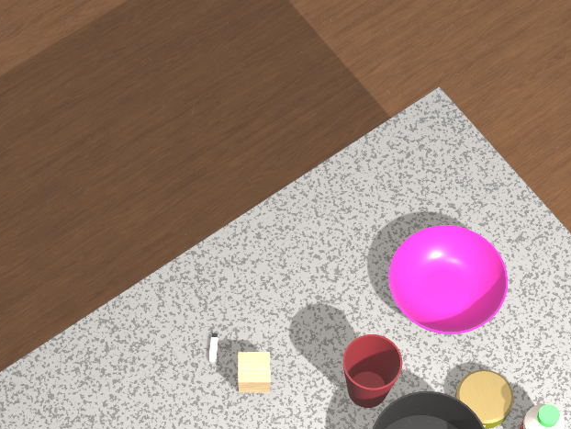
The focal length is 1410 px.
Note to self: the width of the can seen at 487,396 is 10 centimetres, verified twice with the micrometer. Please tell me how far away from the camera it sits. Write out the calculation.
Real size: about 10.0 cm, as given
Edges: (467, 374), (507, 416)
Apparent size = sqrt((507 - 467)^2 + (416 - 374)^2) = 58 px
Depth = focal length * real size / apparent size = 1410 * 10.0 / 58 = 243.1 cm
